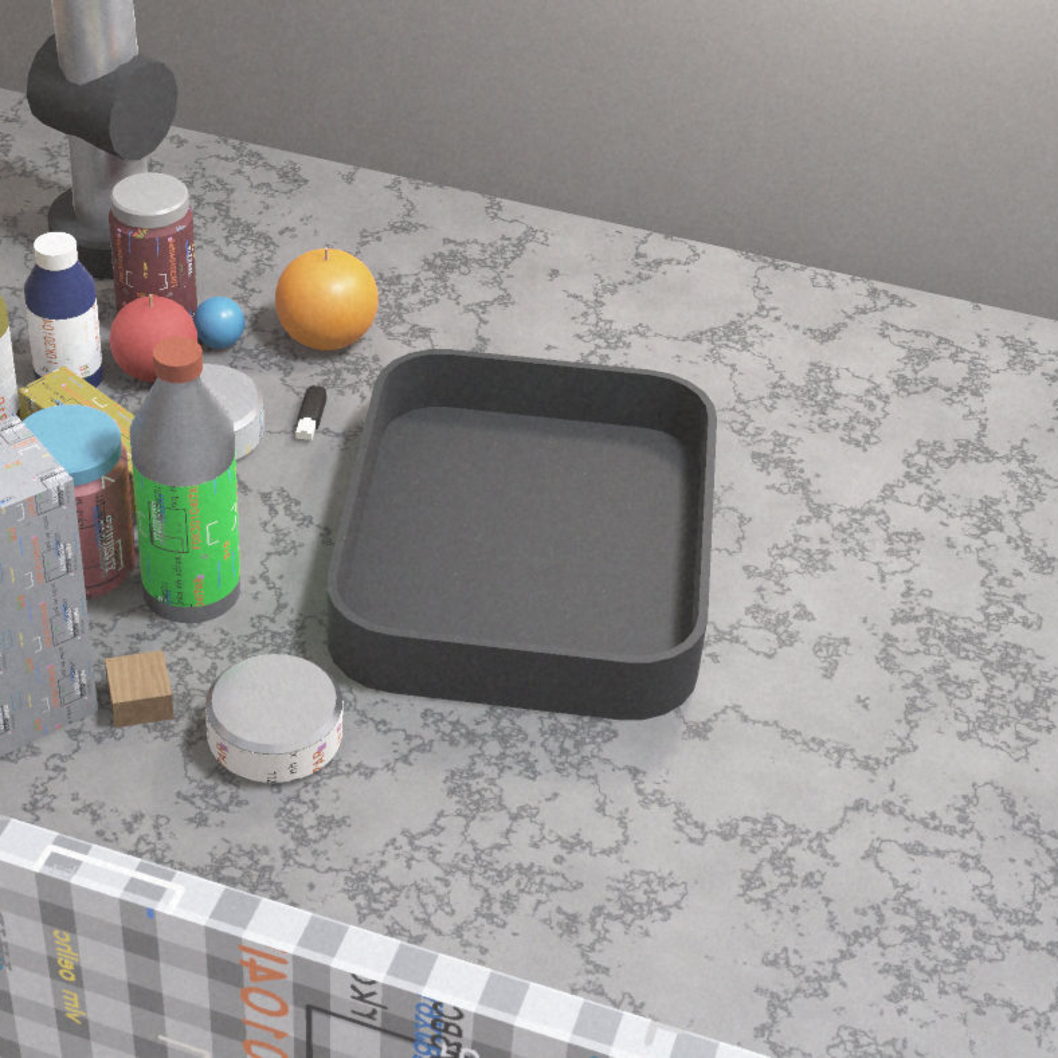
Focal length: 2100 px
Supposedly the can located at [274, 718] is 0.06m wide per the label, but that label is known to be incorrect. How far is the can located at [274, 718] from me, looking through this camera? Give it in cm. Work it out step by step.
True size ≈ 8.3 cm
Edges: (206, 718), (341, 718)
Size in pixels = 341 − 206 = 135 px
Depth = focal length × true size ÷ size in pixels = 2100 × 8.3 ÷ 135 = 129.1 cm
